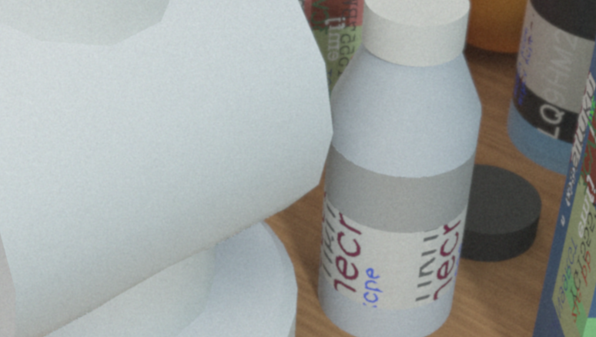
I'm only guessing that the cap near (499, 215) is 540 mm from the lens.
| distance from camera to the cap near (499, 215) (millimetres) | 425 |
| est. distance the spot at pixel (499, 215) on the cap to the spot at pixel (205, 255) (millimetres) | 130 |
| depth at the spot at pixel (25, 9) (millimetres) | 276 |
